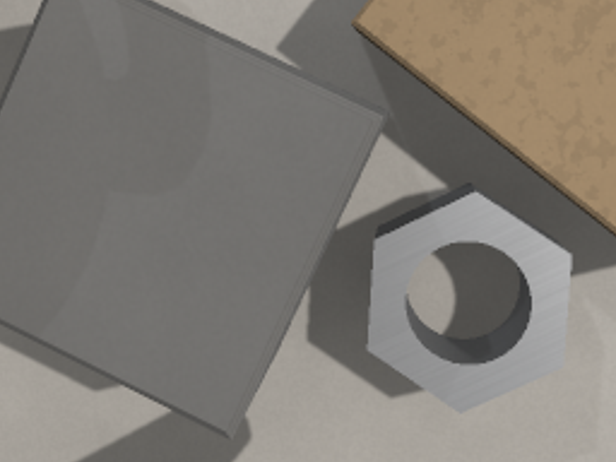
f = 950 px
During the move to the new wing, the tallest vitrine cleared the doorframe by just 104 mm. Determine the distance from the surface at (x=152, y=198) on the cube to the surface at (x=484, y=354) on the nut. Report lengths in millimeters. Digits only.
67
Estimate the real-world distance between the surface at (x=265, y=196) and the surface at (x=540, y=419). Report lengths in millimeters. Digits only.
79
